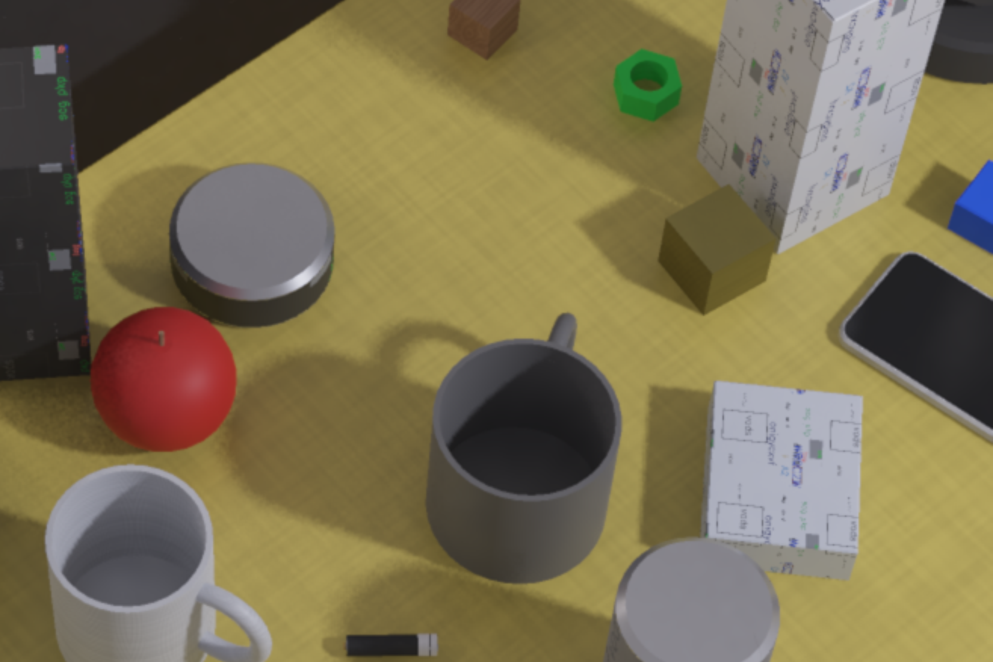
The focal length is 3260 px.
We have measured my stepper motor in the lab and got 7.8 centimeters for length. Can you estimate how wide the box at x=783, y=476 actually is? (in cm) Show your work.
Depth ~ 159.3 cm
Edges: (705, 475), (859, 485)
Size in pixels = sqrt((859 - 705)**2 + (485 - 475)**2) = 154 px
Real size = depth * size in pixels / focal length = 159.3 * 154 / 3260 = 7.5 cm
